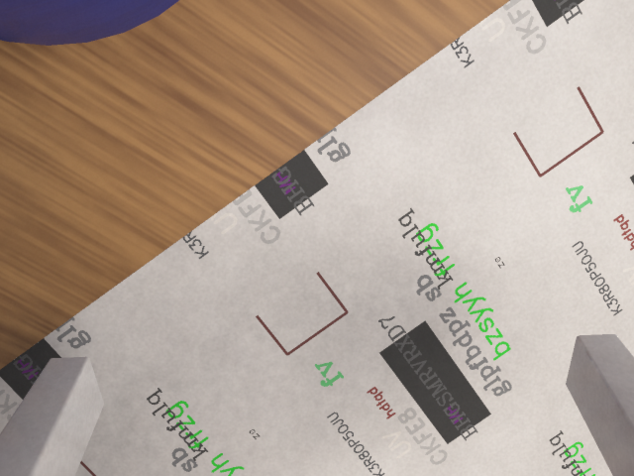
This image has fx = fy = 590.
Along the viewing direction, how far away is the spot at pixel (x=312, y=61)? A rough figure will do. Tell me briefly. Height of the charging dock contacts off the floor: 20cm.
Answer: The camera is 12cm from the spot at pixel (x=312, y=61).
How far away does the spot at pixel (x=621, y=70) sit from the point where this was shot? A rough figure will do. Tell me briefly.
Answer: Approximately 12cm.
